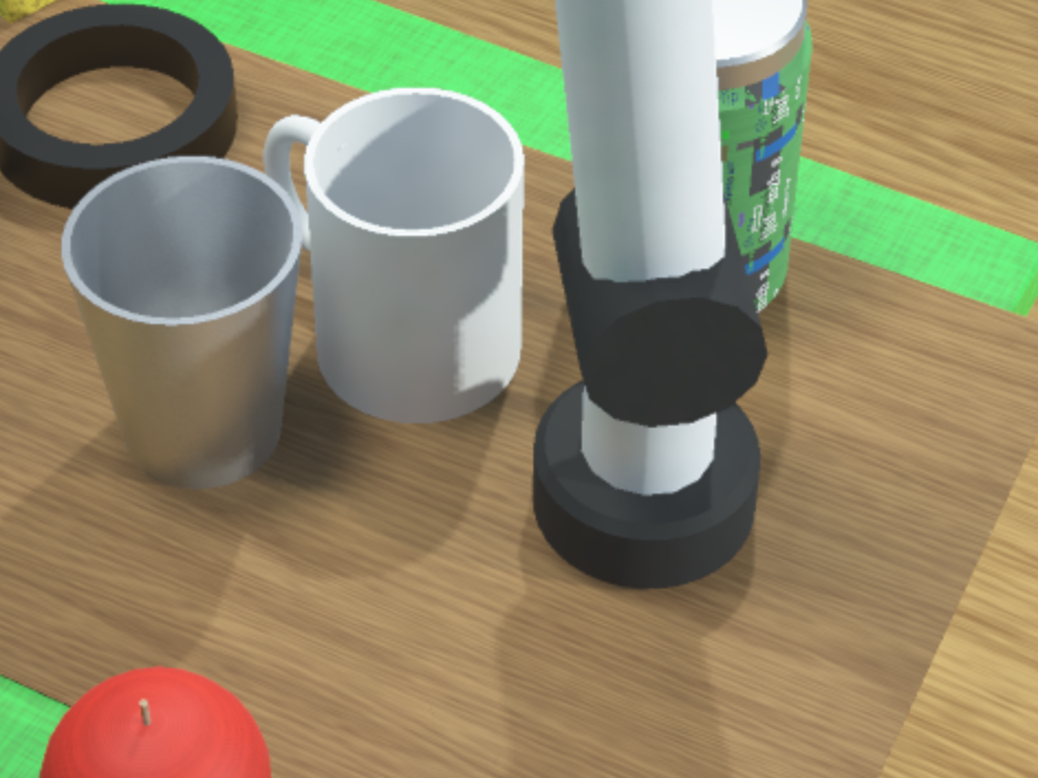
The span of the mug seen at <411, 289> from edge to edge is 0.079 metres.
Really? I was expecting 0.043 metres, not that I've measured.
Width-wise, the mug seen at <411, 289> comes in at 0.079 metres.
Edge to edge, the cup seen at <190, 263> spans 0.071 metres.
